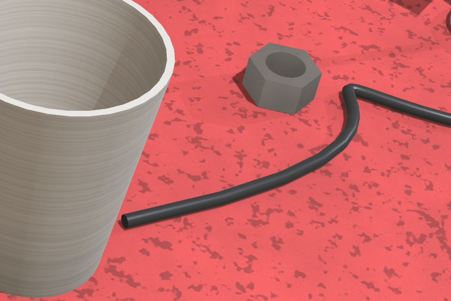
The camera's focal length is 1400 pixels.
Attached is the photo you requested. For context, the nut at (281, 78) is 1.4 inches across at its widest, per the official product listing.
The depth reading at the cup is 19.3 inches.
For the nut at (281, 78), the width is 1.4 inches.
